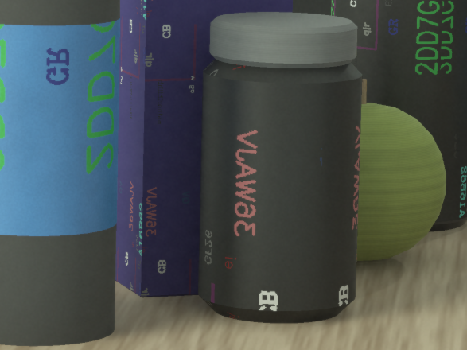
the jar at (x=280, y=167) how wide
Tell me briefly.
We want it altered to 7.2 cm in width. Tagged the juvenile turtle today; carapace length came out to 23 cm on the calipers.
In reality, the jar at (x=280, y=167) is 5.9 cm wide.

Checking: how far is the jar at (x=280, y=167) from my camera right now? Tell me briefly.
Measured from the camera, the jar at (x=280, y=167) is 112.1 cm away.

